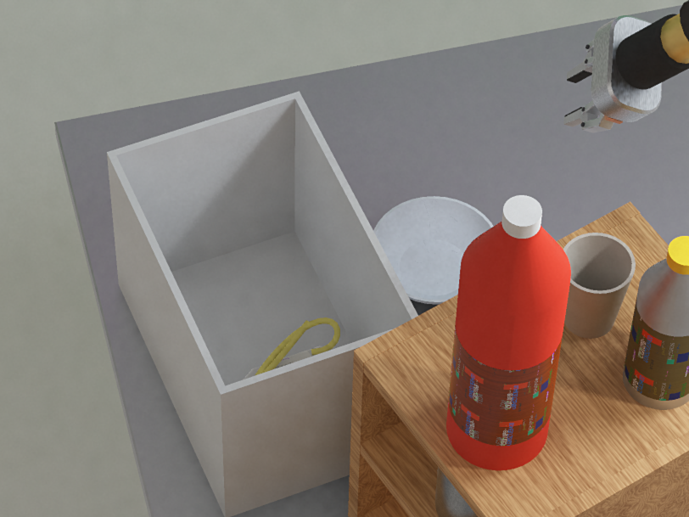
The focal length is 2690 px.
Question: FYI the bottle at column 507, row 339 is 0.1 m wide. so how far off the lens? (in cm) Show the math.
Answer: Actual size = 10.0 cm (from the question)
Opposite edges: (454, 327), (561, 337)
Size in pixels = sqrt((561 - 454)^2 + (337 - 327)^2) = 107 px
Distance from the camera = focal length * actual size / size in pixels = 2690 * 10.0 / 107 = 251.4 cm
